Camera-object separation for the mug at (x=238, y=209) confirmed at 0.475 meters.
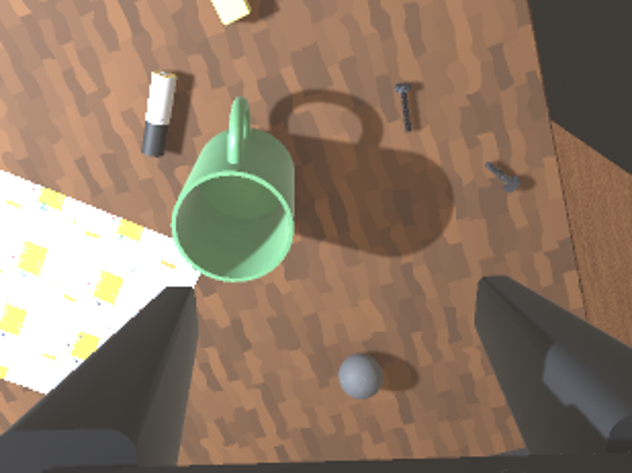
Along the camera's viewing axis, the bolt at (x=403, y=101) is 0.436 meters out.
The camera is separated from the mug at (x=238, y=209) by 0.475 meters.
